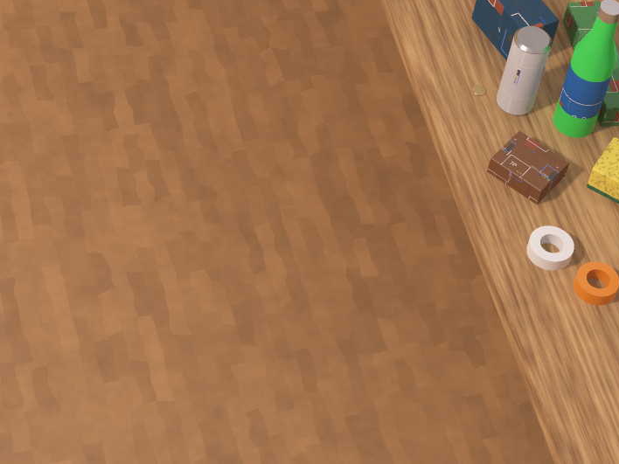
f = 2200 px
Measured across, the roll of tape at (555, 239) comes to 0.06 m.
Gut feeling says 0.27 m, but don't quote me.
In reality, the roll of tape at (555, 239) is 0.06 m wide.
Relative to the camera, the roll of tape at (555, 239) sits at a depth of 2.93 m.
